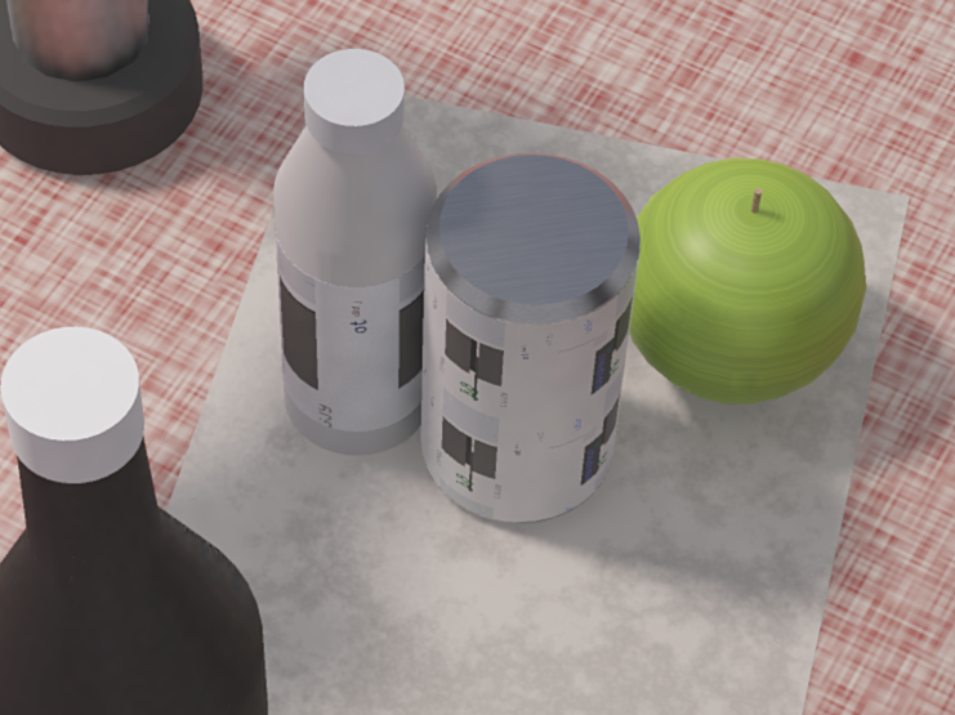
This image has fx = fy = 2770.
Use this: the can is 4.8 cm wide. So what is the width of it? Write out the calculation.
True size ≈ 4.8 cm (your figure)
Answer: 4.8 cm
